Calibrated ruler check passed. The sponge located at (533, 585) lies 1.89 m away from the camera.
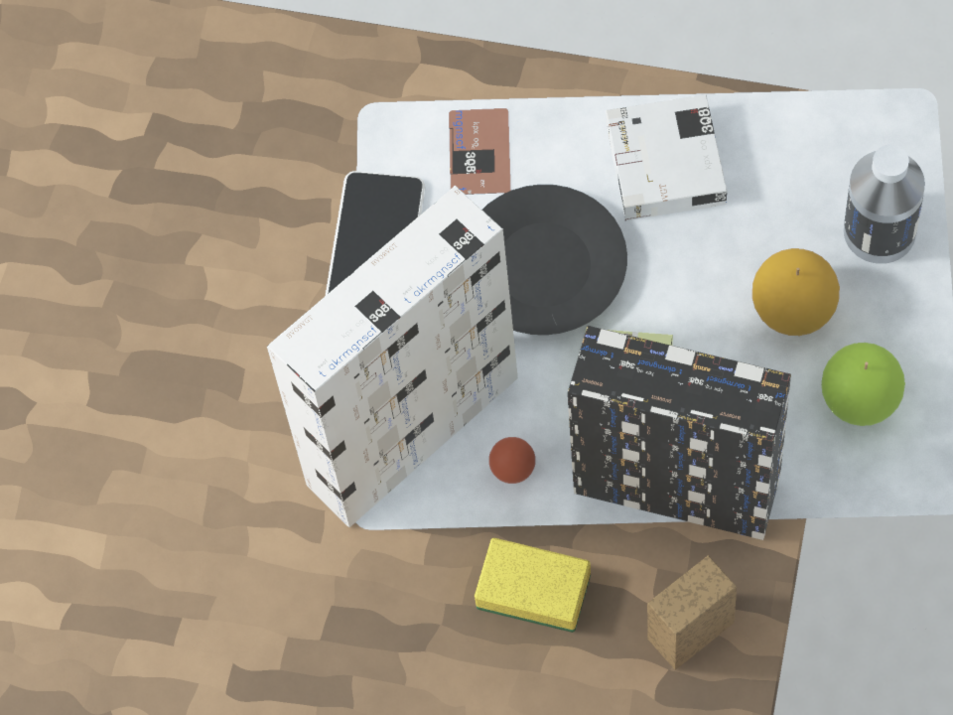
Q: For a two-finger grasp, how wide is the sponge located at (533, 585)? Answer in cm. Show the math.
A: Distance = 189.0 cm (given)
Opposite edges: (524, 619), (541, 549)
Apparent size = √((541 − 524)² + (619 − 549)²) = 72 px
Focal length ≈ 2930 px
Physical size = distance × apparent size / focal length = 189.0 × 72 / 2930 = 4.6 cm
